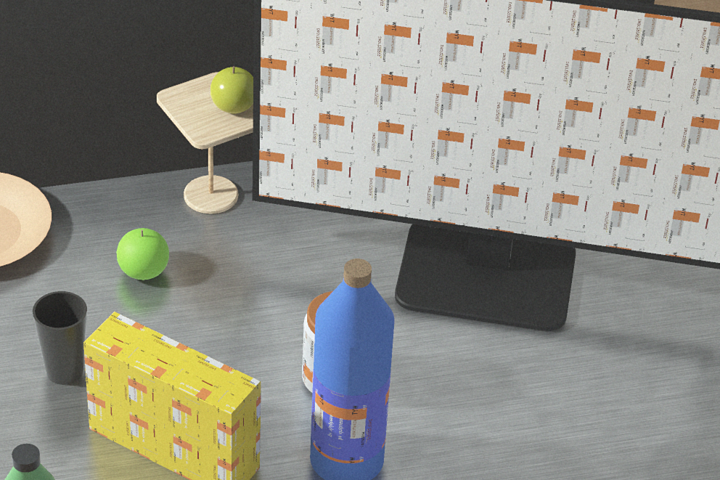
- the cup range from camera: 2.51 m
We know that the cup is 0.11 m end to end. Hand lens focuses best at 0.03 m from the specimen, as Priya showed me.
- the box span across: 0.22 m
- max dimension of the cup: 0.11 m
